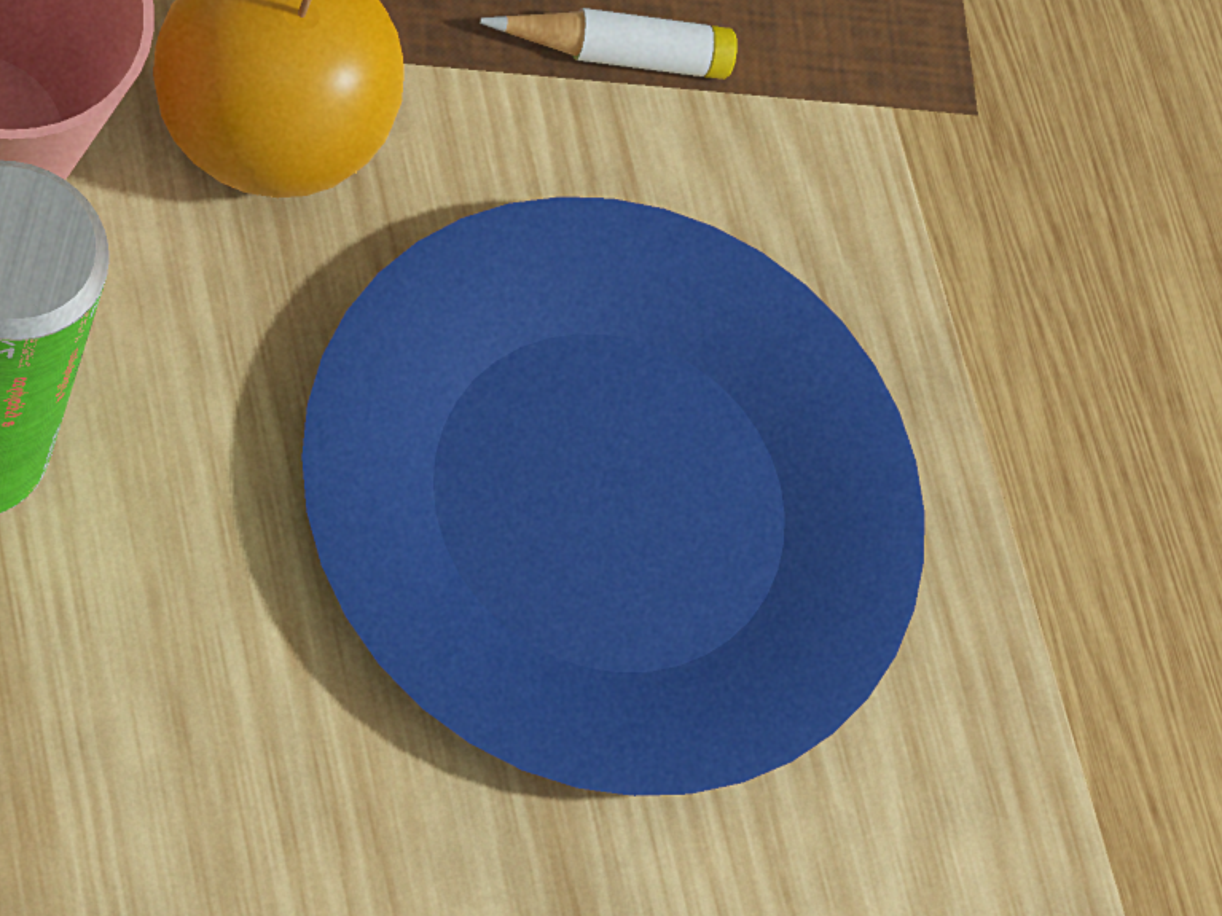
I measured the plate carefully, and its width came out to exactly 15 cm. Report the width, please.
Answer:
15 cm
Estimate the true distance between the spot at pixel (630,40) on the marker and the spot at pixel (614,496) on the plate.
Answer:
12 cm
